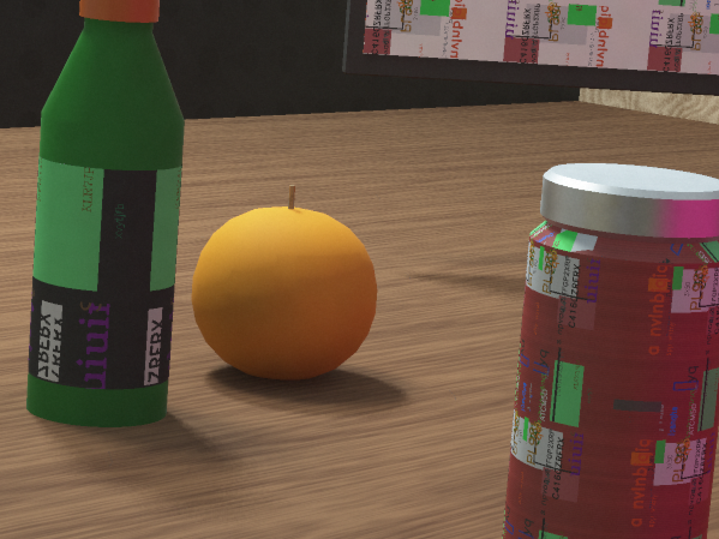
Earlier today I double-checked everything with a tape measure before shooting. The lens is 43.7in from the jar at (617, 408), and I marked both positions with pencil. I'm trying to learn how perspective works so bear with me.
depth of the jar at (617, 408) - 43.7in
